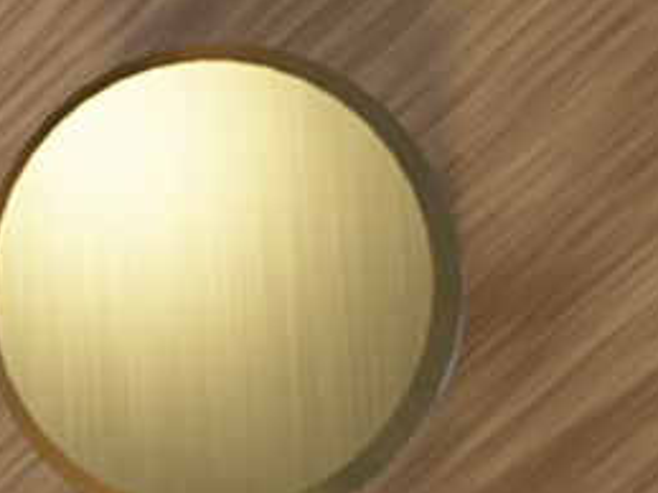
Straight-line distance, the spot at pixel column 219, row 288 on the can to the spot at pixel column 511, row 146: 0.12 m.
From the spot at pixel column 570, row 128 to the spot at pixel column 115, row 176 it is 0.13 m.
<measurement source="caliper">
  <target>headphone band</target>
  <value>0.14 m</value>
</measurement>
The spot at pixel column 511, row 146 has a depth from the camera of 0.29 m.
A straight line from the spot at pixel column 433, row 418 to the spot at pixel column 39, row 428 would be 0.12 m long.
